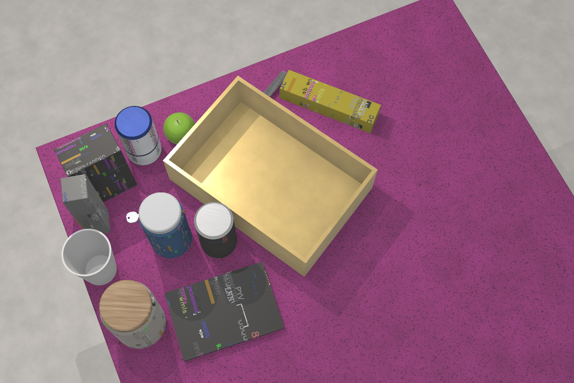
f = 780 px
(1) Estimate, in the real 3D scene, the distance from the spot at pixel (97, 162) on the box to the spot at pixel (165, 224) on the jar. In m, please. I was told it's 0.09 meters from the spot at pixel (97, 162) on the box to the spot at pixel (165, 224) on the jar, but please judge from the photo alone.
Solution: About 0.16 meters apart.
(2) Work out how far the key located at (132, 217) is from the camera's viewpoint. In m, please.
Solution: That's 1.43 meters.
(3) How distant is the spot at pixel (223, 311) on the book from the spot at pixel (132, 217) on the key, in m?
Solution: Around 0.25 meters.
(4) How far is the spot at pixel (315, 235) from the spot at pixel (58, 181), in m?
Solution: About 0.49 meters.
